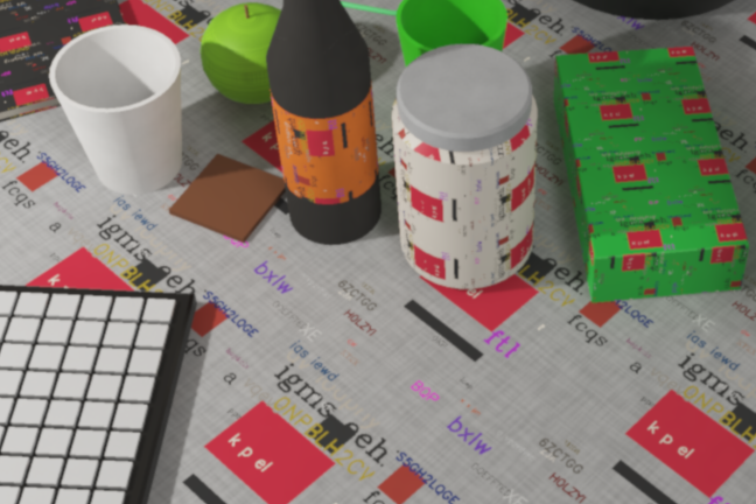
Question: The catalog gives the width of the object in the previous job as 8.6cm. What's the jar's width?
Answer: 8.1cm

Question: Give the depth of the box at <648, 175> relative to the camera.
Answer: 97.5cm

